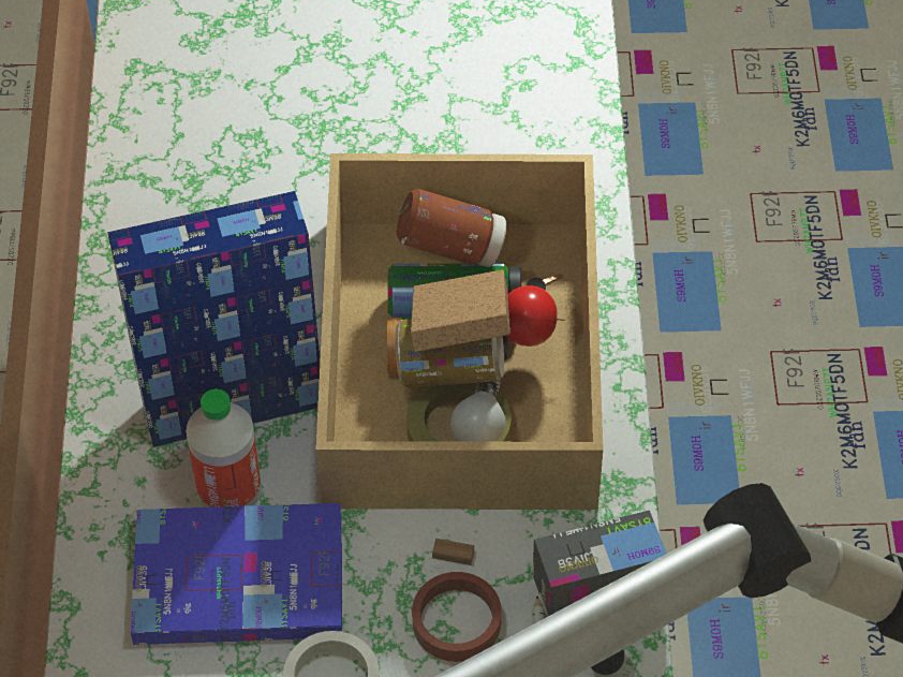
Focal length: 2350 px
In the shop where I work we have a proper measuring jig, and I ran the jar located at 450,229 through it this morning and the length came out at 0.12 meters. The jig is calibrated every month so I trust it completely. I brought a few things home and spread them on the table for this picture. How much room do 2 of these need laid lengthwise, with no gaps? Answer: 0.24 meters
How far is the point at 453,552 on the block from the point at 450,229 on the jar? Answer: 0.37 meters
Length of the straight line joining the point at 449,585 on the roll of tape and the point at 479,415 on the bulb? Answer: 0.19 meters
